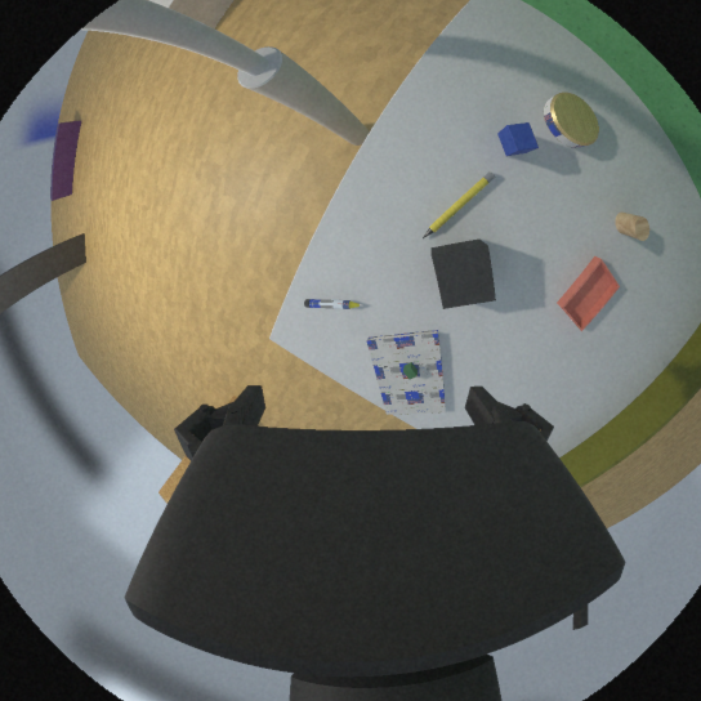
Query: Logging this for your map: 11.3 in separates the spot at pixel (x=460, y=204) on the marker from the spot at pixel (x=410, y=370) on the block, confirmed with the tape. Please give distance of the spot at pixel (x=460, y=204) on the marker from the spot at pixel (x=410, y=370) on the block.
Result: 11.3 in
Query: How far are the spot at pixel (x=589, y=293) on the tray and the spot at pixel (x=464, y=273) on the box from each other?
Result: Roughly 10 in
